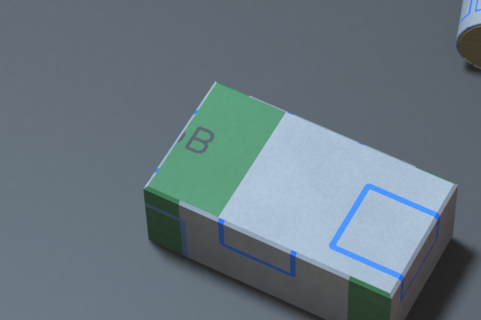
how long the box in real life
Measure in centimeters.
6.9
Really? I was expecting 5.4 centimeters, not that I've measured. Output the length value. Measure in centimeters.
6.9
